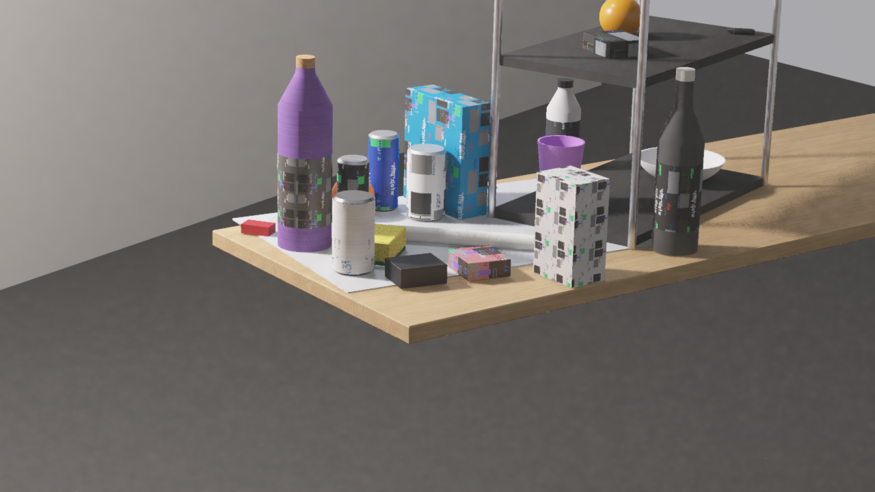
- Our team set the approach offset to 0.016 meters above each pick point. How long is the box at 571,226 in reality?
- Approx. 0.19 meters.
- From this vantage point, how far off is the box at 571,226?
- Approx. 3.03 meters.
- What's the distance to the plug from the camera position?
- Approx. 3.53 meters.
